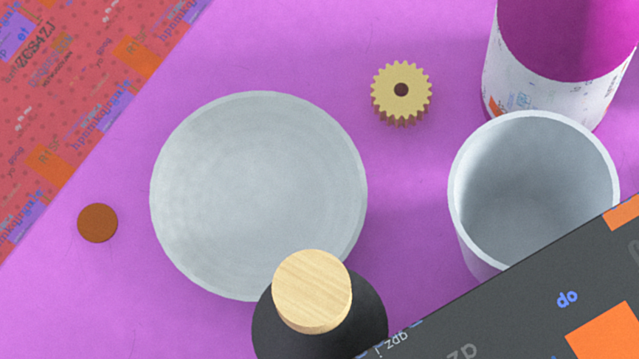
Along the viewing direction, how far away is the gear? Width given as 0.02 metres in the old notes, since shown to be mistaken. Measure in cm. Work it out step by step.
Actual span ≈ 3.2 cm
Edge pixels: (370, 94), (431, 94)
Apparent span = 431 − 370 = 61 px
Focal length ≈ 1590 px
Depth = focal length × actual span / apparent span = 1590 × 3.2 / 61 = 83.4 cm
